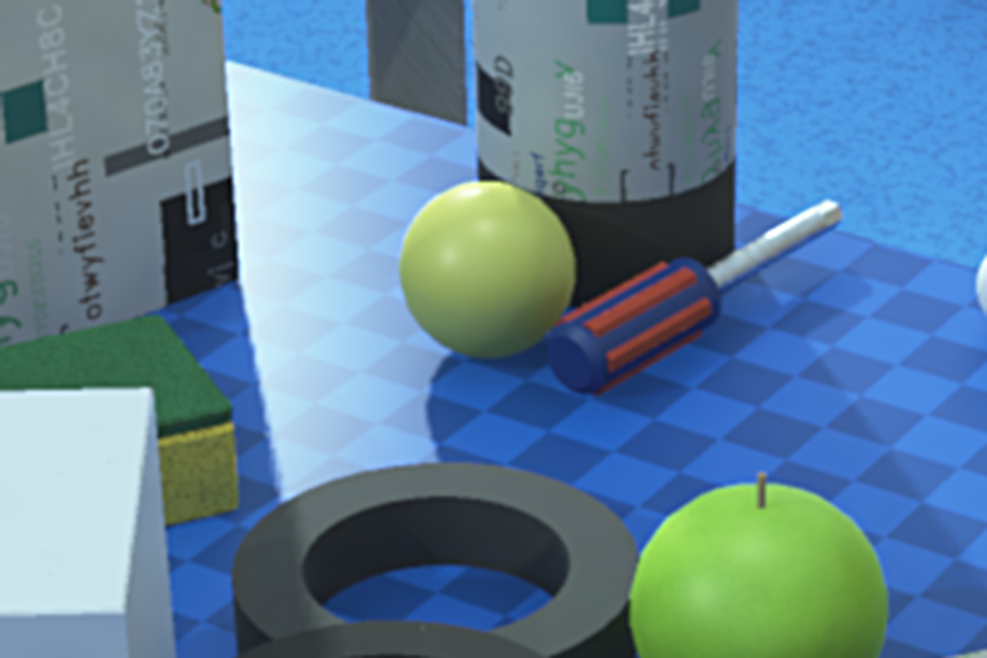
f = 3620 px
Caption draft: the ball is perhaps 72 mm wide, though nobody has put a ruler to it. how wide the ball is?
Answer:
55 mm.
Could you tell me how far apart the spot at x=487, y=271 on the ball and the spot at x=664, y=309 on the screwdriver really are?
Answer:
61 mm.
